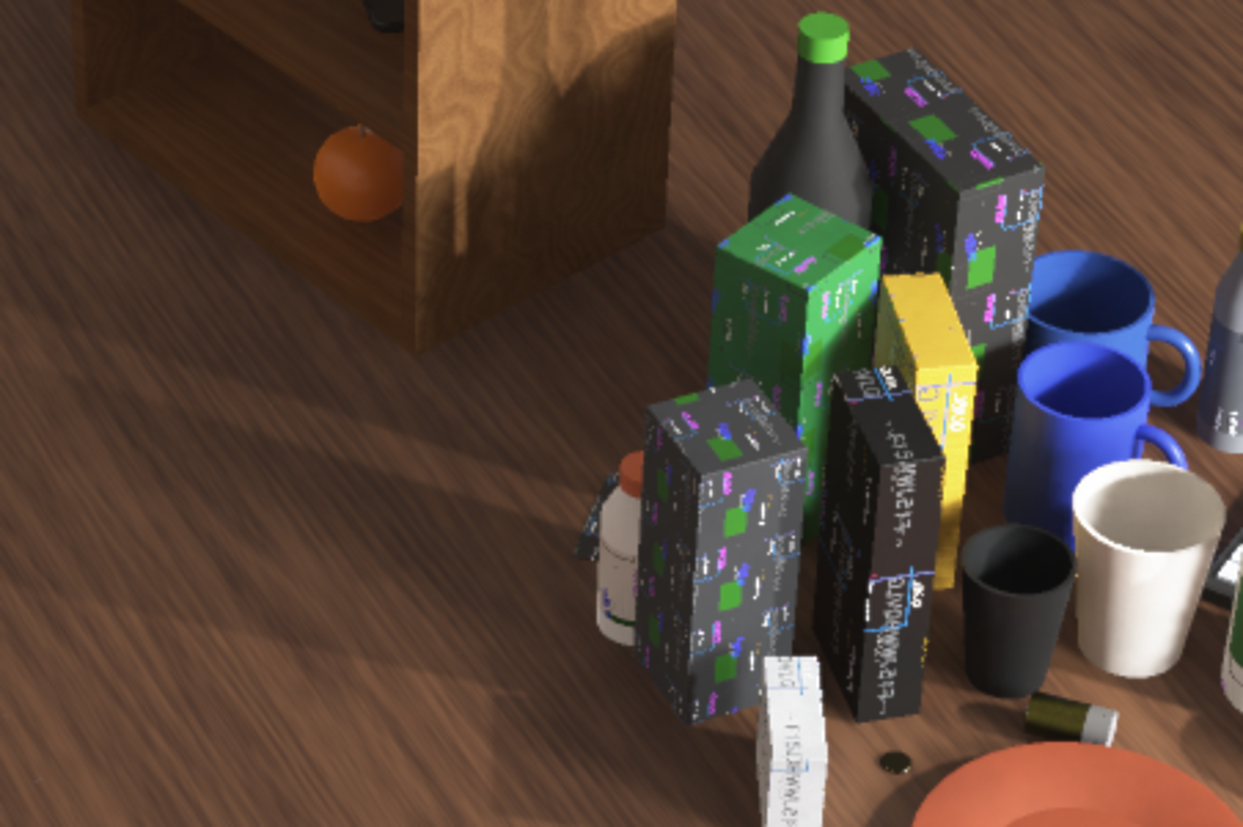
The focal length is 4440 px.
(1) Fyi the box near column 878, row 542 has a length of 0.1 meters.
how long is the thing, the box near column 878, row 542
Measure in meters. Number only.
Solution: 0.1
